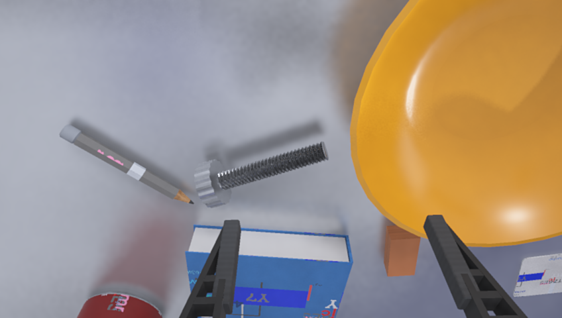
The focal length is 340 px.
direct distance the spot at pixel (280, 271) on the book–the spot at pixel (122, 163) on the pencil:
130 mm.
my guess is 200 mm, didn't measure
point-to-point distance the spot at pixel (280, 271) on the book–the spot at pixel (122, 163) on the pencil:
130 mm.
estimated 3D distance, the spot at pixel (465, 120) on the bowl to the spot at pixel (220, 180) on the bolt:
146 mm.
